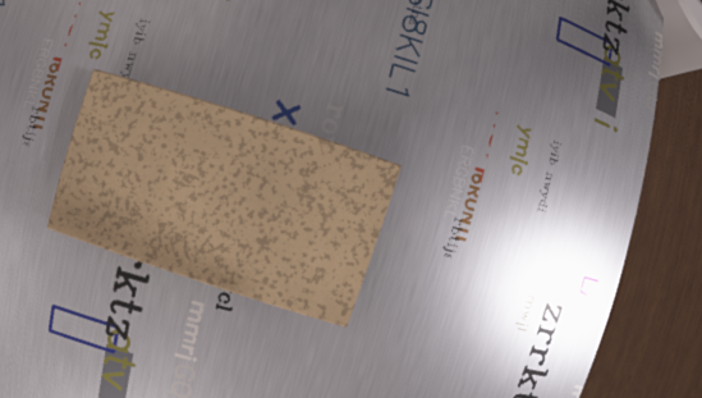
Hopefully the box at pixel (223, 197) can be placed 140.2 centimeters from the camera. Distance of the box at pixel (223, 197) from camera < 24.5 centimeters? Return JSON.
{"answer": true}
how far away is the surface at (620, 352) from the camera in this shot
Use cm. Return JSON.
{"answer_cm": 121}
